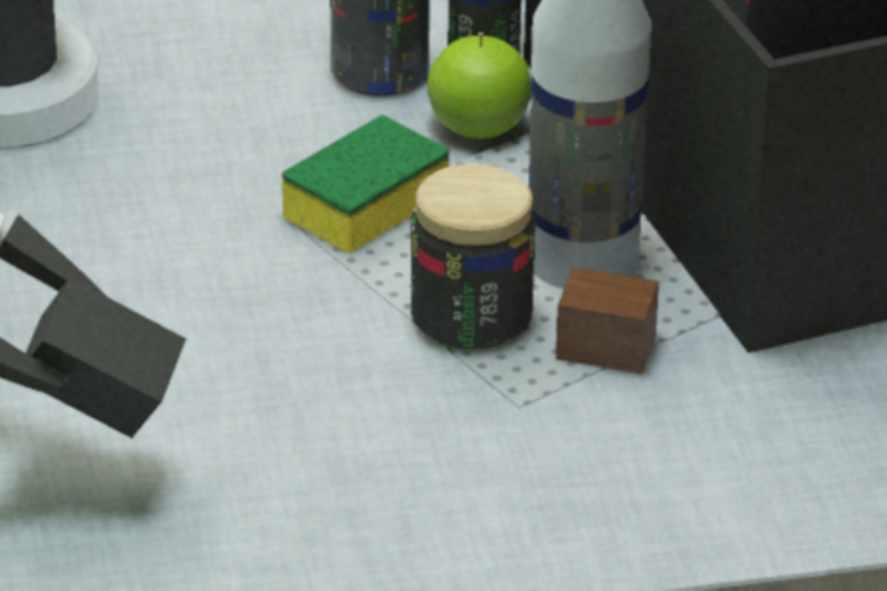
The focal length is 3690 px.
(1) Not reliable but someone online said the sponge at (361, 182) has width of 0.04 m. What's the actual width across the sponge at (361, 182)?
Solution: 0.07 m
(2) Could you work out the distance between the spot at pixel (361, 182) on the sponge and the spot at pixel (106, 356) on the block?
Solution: 0.33 m
